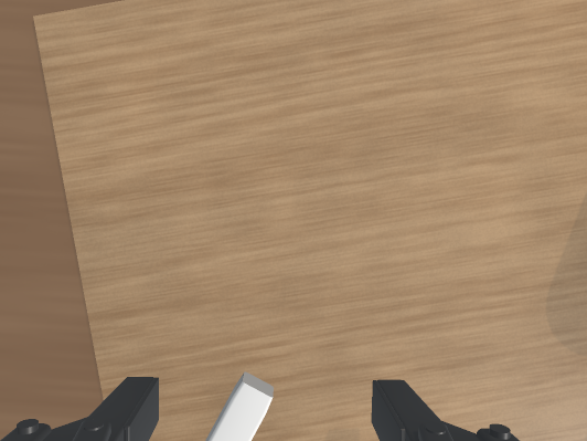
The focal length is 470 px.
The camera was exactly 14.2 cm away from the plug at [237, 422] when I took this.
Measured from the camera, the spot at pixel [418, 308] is 15.5 cm away.
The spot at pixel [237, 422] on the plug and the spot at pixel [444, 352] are 7 cm apart.
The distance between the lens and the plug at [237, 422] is 14.2 cm.
